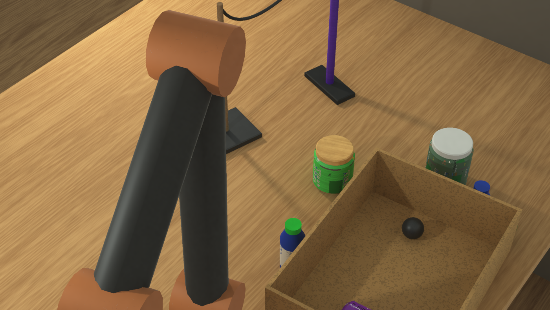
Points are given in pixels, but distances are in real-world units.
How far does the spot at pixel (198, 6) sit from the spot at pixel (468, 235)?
~37.9 in.
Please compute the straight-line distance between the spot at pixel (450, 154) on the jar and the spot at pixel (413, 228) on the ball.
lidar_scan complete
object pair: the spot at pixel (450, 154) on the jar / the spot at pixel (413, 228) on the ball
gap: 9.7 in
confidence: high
9.7 in.
